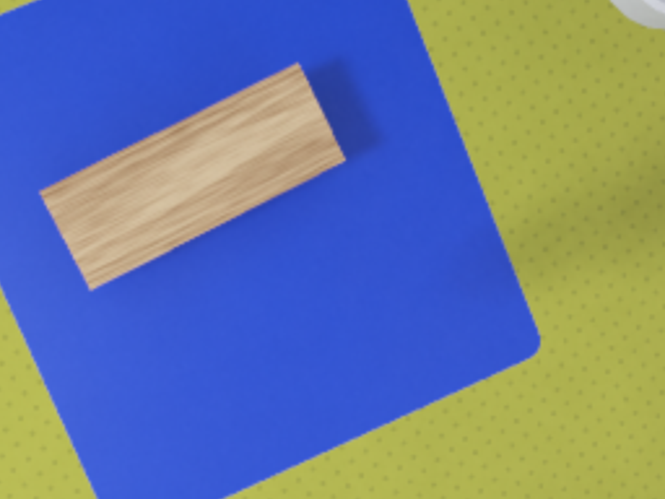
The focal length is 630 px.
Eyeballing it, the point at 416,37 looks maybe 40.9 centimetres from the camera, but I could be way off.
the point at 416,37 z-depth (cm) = 39
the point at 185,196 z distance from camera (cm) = 31.4
